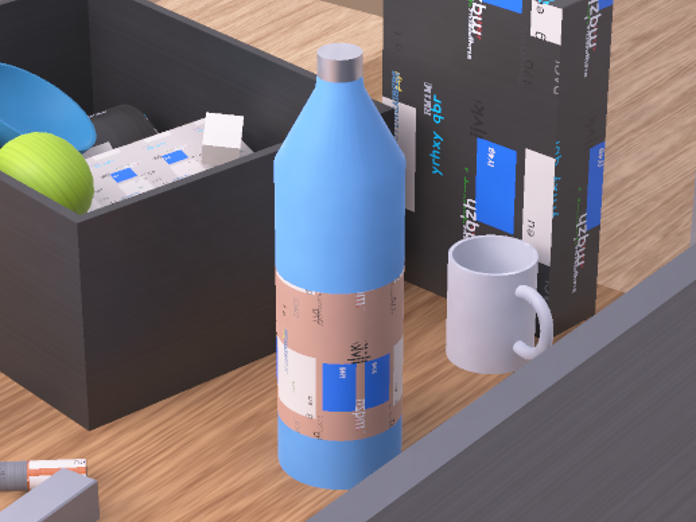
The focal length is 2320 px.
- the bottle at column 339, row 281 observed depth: 1.55 metres
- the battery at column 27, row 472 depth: 1.61 metres
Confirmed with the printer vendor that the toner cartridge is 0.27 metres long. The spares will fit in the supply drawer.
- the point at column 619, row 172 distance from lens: 4.23 metres
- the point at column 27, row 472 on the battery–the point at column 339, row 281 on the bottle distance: 0.26 metres
